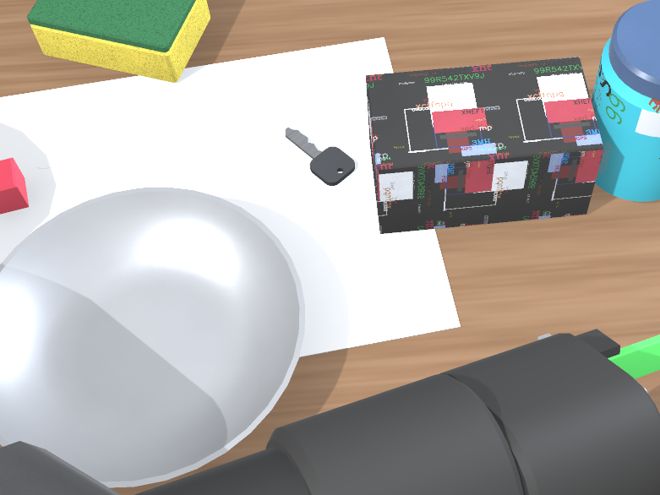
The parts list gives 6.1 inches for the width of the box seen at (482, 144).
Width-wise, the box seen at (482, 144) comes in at 6.1 inches.
